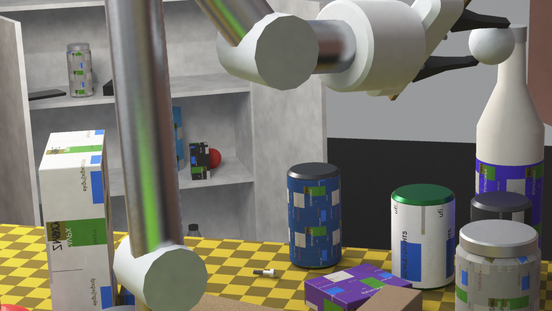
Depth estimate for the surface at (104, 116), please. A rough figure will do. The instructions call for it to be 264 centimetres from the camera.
Approximately 308 centimetres.
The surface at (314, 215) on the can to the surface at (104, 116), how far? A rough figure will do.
Approximately 195 centimetres.
